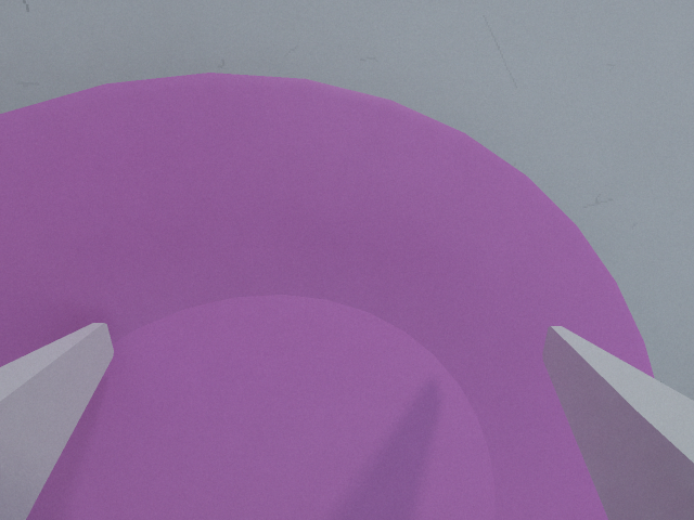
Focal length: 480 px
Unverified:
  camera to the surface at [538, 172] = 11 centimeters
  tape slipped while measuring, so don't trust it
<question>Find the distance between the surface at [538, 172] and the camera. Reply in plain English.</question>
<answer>Maybe 14.8 centimeters.</answer>
